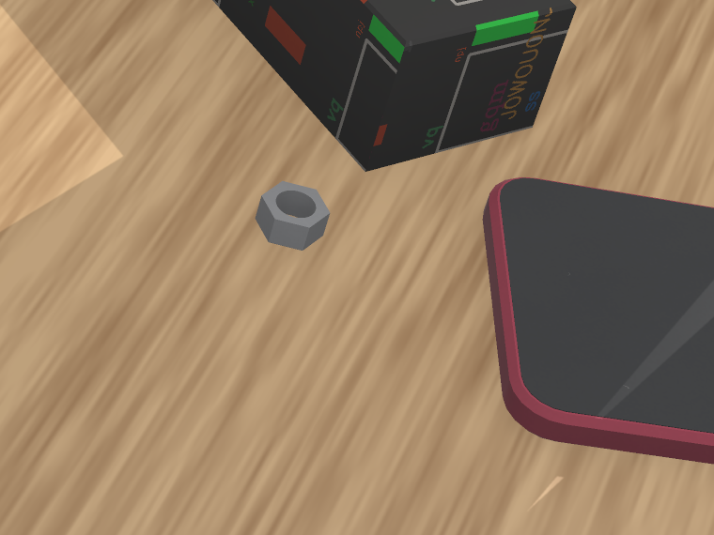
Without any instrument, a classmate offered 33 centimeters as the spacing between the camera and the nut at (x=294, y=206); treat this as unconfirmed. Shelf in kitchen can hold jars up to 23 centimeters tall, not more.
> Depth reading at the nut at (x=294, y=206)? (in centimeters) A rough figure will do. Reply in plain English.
About 53 centimeters from the camera.
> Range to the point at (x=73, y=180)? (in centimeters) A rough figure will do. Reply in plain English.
Roughly 52 centimeters.
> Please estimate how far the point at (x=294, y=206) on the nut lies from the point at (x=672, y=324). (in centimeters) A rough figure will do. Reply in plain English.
~8 centimeters
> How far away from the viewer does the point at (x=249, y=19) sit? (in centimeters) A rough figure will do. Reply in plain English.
That's 57 centimeters.
